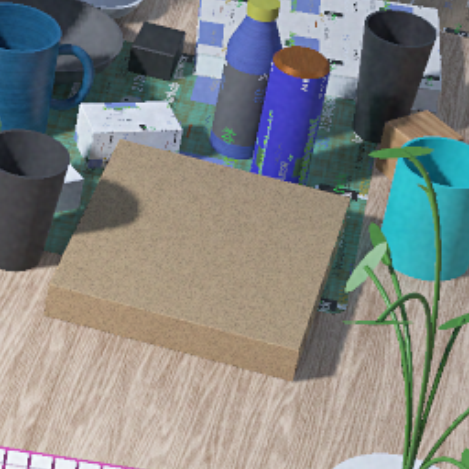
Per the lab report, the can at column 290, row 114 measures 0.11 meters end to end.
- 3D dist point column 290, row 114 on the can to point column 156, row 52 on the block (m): 0.2
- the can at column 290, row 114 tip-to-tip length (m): 0.11
